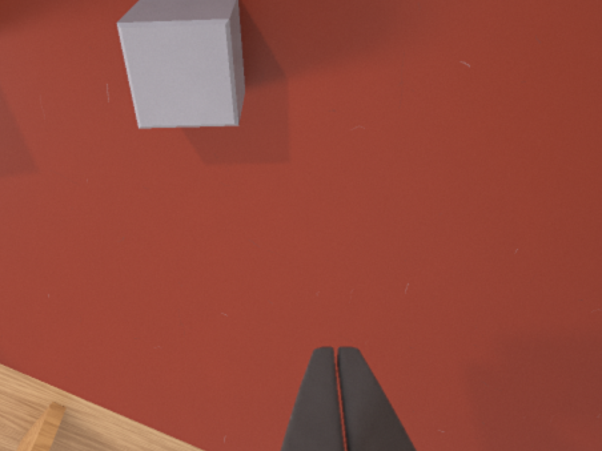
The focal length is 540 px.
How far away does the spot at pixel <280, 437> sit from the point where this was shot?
Its depth is about 14.4 in.
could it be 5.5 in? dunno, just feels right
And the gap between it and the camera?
The spot at pixel <280, 437> sits about 14.4 in away.
